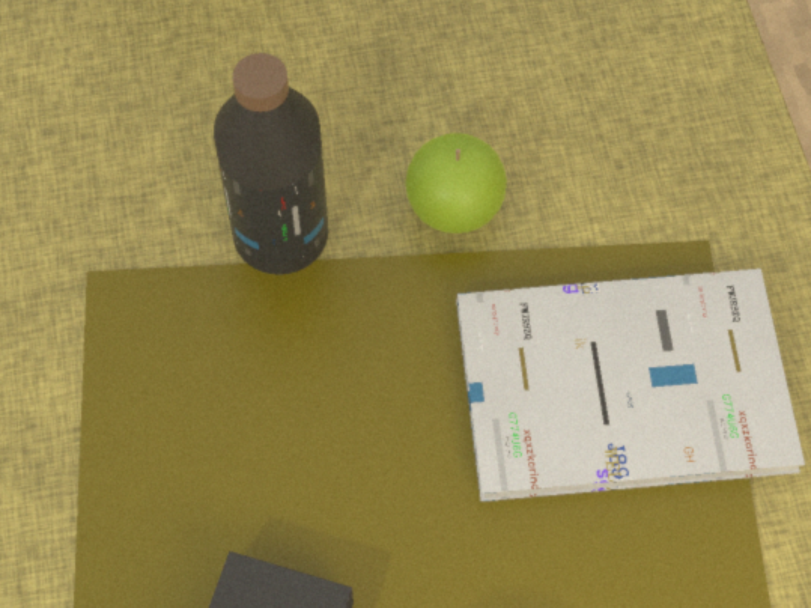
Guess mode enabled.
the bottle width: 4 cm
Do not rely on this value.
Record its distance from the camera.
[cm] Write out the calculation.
Real size ≈ 6.0 cm
Edges: (219, 167), (323, 159)
Size in pixels = √((323 − 219)² + (167 − 159)²) = 104 px
Focal length ≈ 1610 px
Depth = focal length × real size / size in pixels = 1610 × 6.0 / 104 = 92.9 cm
